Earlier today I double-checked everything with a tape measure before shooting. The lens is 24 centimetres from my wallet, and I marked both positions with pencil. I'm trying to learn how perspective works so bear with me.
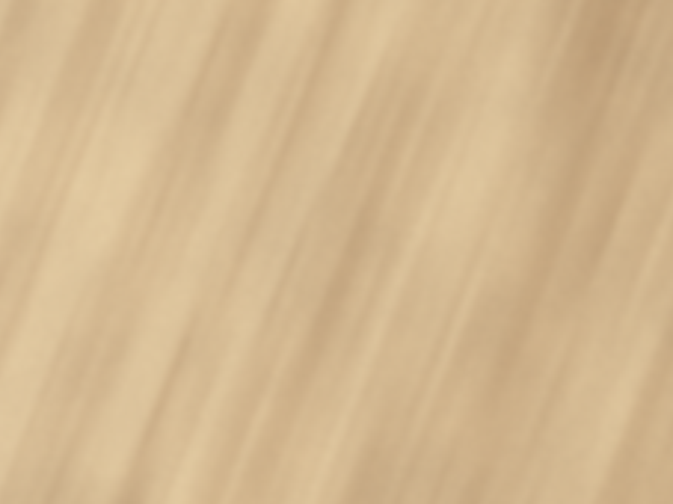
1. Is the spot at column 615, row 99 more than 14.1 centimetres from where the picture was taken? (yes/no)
Yes
